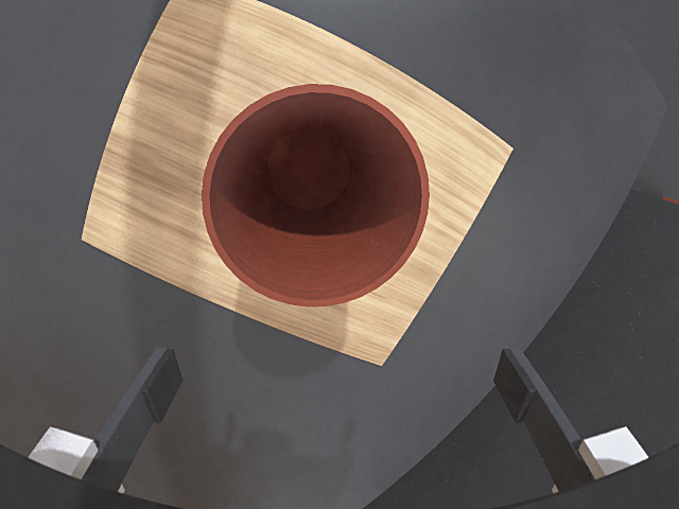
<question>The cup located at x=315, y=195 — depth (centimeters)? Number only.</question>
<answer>22.5</answer>
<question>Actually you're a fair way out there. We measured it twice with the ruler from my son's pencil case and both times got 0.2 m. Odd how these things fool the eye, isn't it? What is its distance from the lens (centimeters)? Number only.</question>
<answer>20</answer>
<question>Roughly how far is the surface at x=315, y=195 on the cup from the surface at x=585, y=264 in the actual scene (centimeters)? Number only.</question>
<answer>23.2</answer>
